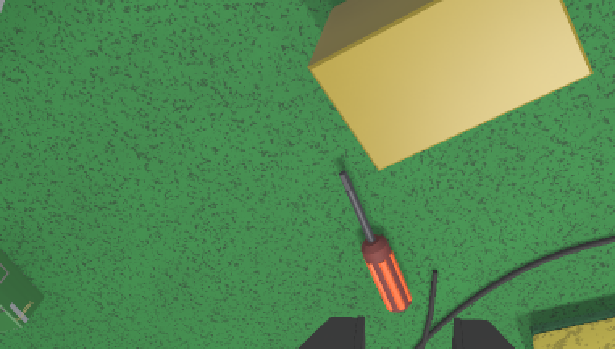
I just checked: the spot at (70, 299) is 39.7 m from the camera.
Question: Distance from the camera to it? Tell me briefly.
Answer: It looks closer to 39.7 centimeters, so I'd double-check that 39.7 m.

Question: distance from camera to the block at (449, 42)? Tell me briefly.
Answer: 19.7 centimeters from the camera.

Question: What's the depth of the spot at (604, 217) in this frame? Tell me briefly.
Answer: About 29.9 centimeters.

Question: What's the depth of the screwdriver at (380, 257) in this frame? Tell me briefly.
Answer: It's roughly 31.9 centimeters from the lens.

